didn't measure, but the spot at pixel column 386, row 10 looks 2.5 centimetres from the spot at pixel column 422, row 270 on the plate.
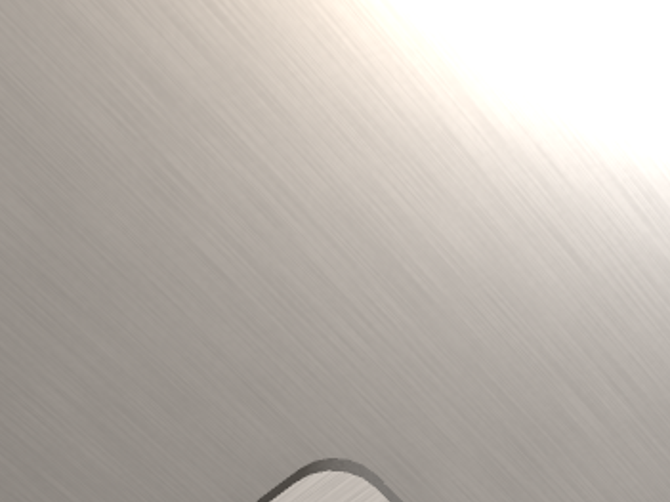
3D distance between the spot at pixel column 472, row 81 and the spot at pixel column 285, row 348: 4.1 centimetres
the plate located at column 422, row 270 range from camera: 10.9 centimetres
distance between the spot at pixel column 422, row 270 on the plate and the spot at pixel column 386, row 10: 3.1 centimetres
